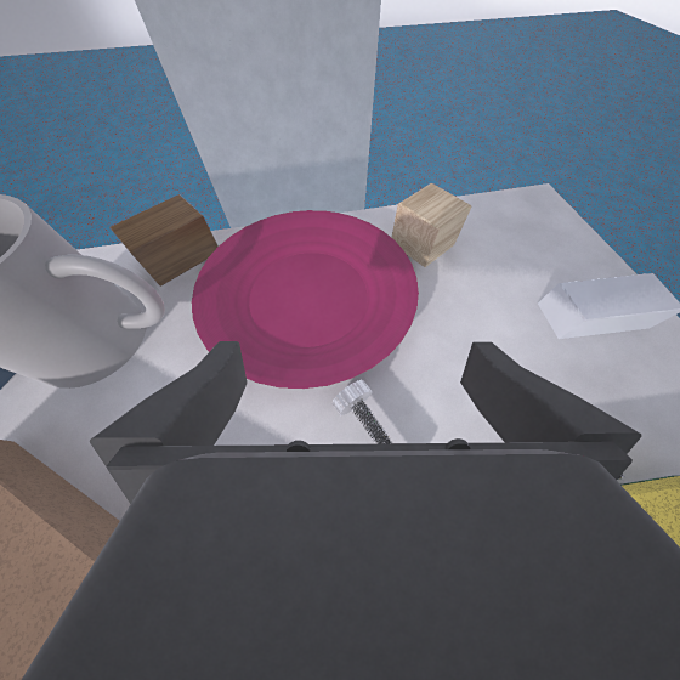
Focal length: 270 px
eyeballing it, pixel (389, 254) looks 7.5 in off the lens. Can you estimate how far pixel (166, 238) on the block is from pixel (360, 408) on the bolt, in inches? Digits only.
7.4
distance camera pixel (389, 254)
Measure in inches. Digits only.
8.6
